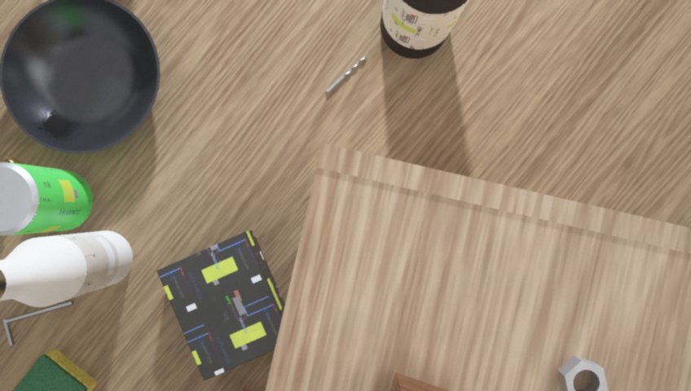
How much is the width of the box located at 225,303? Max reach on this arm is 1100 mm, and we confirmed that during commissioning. 103 mm
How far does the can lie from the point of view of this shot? 532 mm
